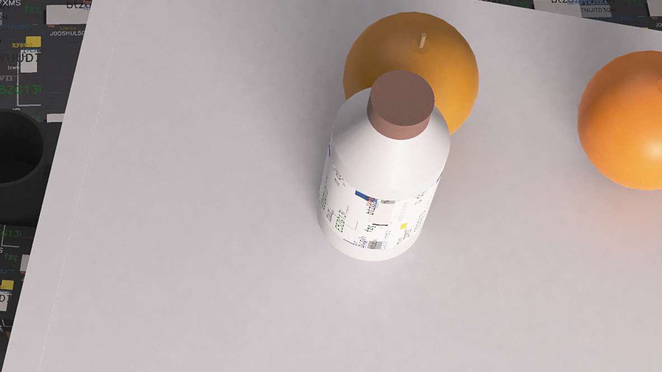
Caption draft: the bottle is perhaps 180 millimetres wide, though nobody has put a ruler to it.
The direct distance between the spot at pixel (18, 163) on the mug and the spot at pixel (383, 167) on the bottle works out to 668 millimetres.
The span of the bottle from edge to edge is 56 millimetres.
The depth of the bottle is 678 millimetres.
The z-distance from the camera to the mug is 1263 millimetres.
